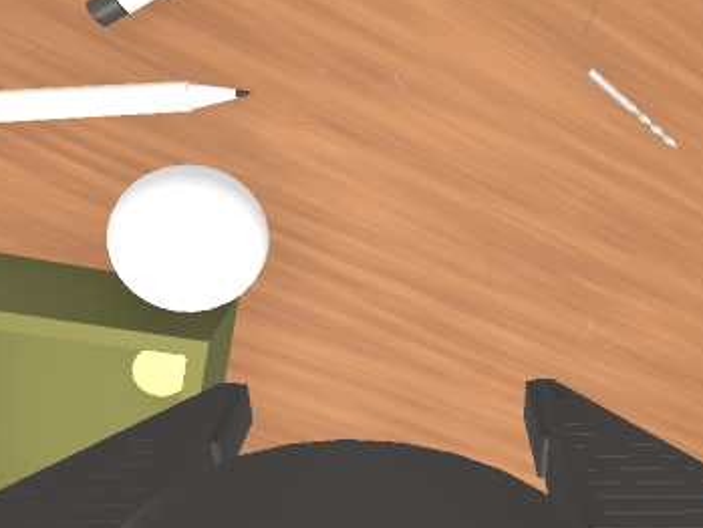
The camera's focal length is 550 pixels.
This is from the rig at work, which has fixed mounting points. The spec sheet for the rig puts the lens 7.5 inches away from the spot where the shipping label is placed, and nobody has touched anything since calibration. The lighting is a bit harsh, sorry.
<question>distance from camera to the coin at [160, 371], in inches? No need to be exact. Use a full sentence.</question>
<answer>The distance between the lens and the coin at [160, 371] is 11 inches.</answer>
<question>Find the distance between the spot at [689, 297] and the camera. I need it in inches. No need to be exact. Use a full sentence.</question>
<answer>The depth of the spot at [689, 297] is 11 inches.</answer>
